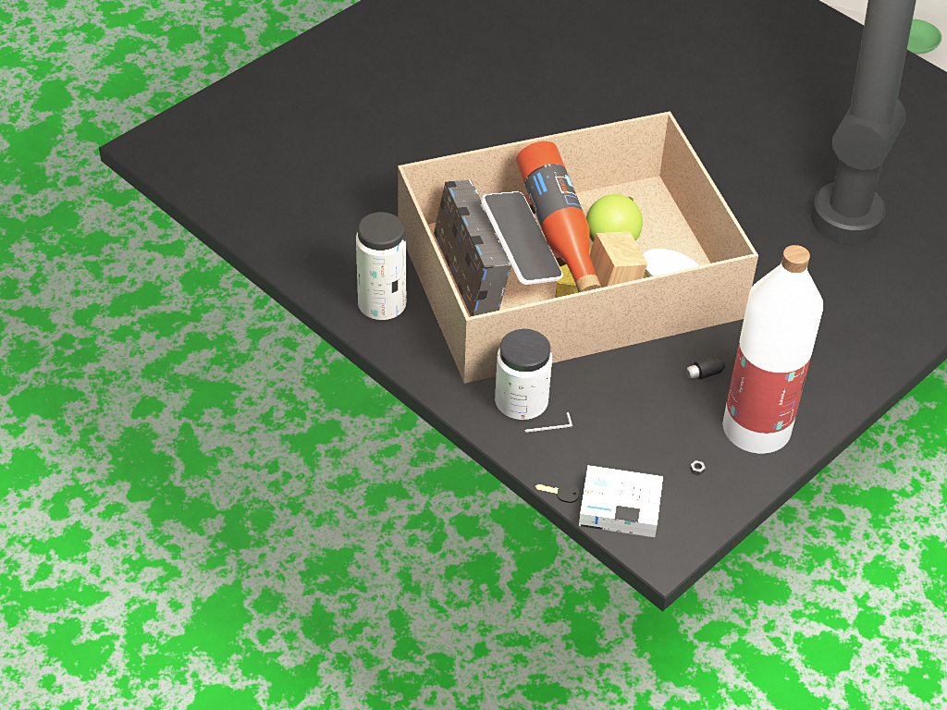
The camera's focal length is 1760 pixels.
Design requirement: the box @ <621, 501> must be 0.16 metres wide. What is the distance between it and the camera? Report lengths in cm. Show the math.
Physical size ≈ 9.3 cm
Endpoints: (583, 495), (658, 507)
Size in the image = sqrt((658 - 583)^2 + (507 - 495)^2) = 76 px
Distance from the camera = focal length * physical size / size in the image = 1760 * 9.3 / 76 = 215.4 cm
